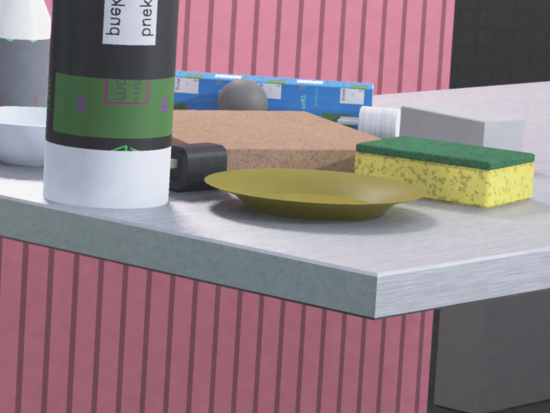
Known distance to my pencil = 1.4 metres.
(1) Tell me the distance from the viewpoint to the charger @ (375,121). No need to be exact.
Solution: Around 2.4 metres
